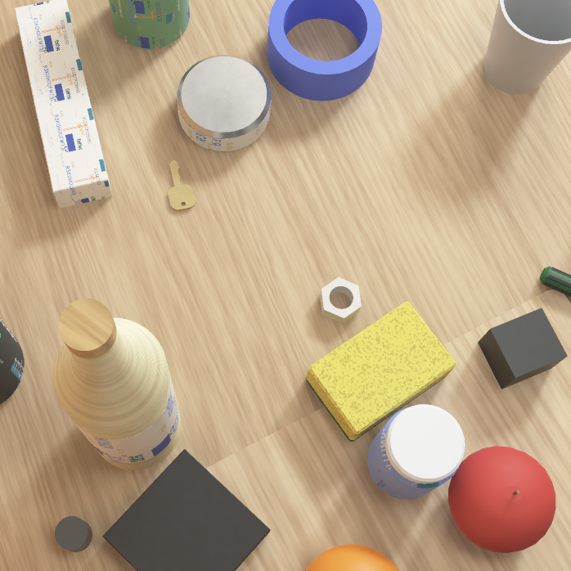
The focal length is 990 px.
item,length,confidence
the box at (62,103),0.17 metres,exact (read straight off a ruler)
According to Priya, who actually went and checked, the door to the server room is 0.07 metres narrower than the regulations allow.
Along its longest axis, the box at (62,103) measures 0.17 metres.
